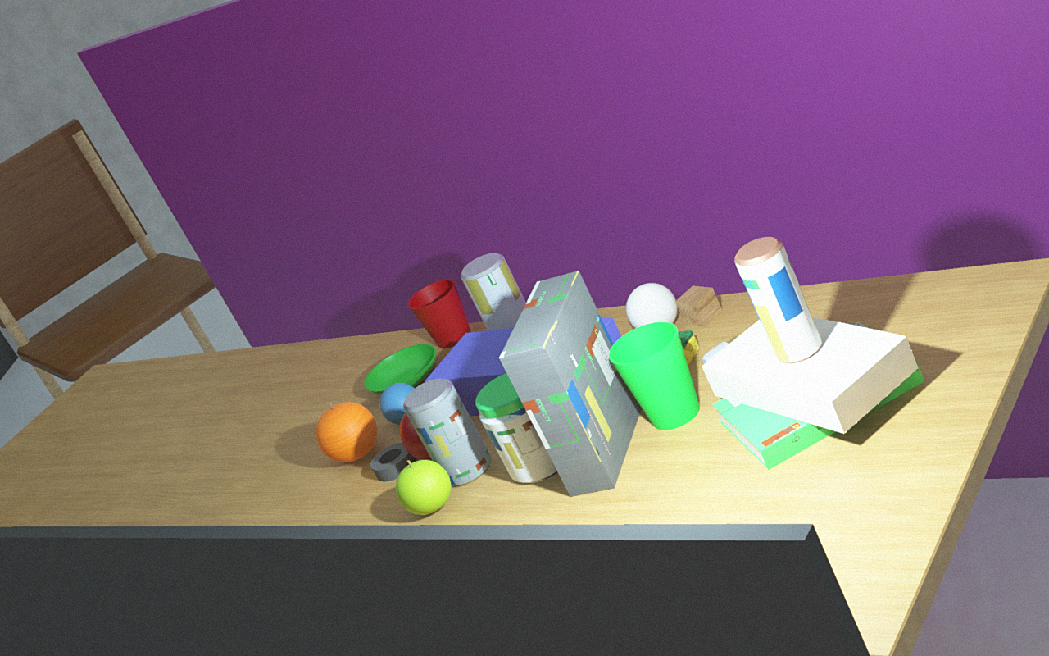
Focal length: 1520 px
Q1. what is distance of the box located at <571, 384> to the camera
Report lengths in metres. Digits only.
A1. 1.67

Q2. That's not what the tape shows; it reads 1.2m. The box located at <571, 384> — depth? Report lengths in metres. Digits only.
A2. 1.2

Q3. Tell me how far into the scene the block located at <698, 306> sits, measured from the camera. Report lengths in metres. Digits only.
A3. 1.39

